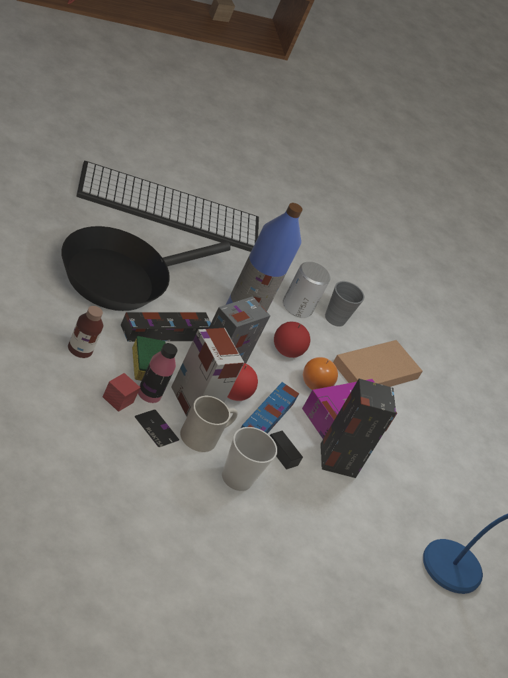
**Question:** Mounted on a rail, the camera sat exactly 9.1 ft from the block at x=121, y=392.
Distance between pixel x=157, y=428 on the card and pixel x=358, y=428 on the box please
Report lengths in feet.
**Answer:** Straight line: 1.3 ft.

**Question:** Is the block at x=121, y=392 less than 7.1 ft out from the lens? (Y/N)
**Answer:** N.

